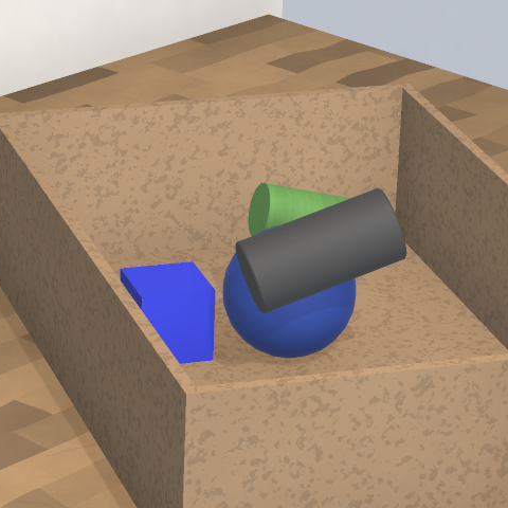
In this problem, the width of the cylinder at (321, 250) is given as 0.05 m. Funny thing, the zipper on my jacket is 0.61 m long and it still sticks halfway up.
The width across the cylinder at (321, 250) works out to 0.05 m.
